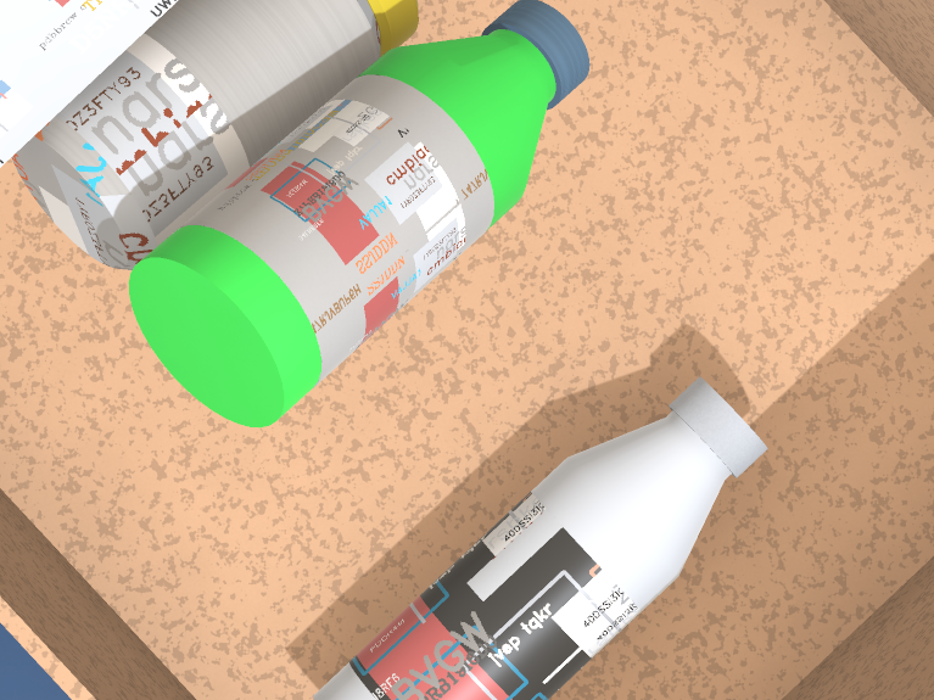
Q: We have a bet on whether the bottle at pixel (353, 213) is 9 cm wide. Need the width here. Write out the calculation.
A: Distance from the camera ~ 99.7 cm
Opposite edges: (303, 123), (438, 273)
Size in pixels = sqrt((438 - 303)**2 + (273 - 123)**2) = 202 px
Focal length ~ 3650 px
Physical size = distance from the camera * size in pixels / focal length = 99.7 * 202 / 3650 = 5.5 cm
